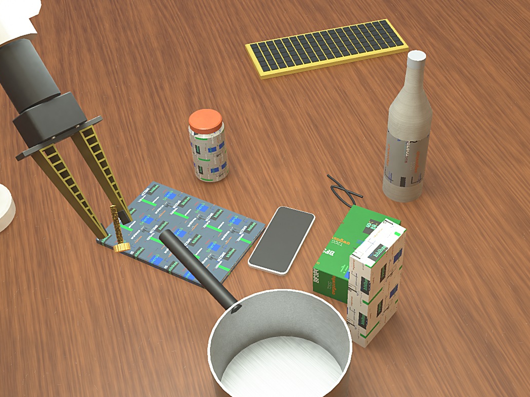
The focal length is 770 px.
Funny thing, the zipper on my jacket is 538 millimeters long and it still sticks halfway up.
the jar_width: 62 millimeters
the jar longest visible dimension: 141 millimeters
